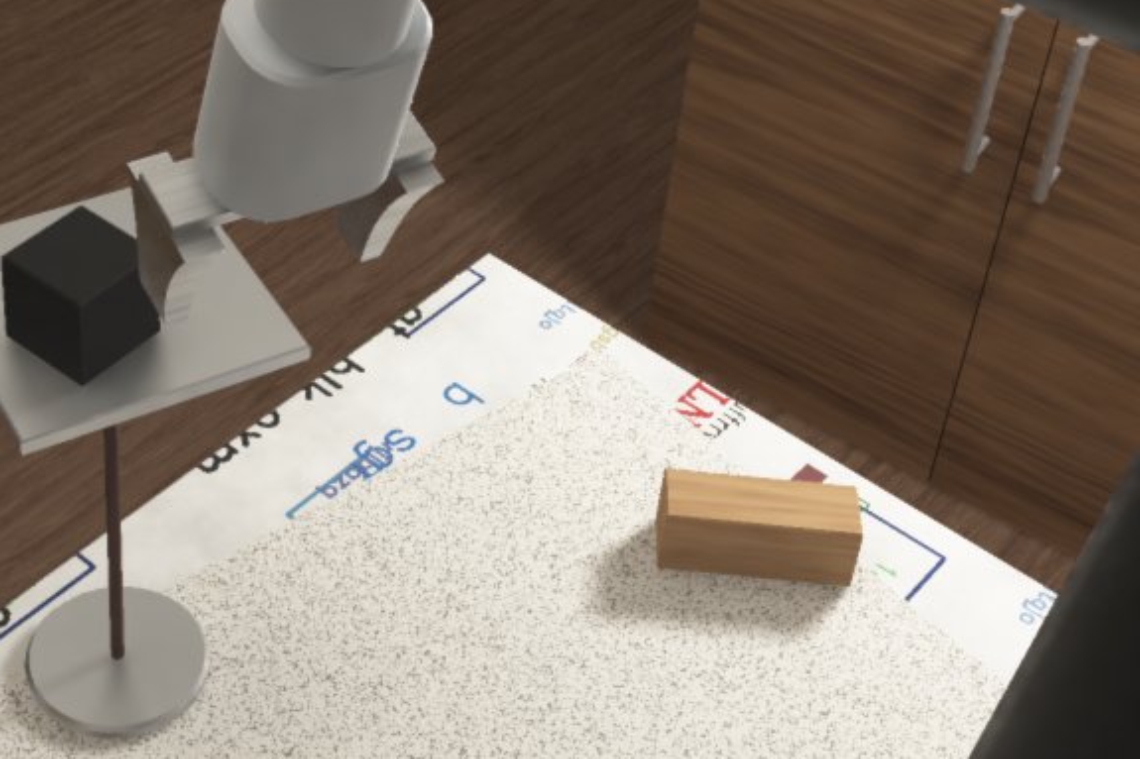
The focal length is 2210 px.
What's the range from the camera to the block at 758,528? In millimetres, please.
1063
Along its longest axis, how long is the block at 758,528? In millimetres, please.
98
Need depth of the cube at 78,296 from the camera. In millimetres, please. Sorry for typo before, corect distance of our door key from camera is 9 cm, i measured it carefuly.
824
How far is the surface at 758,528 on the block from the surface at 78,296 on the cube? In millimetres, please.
402
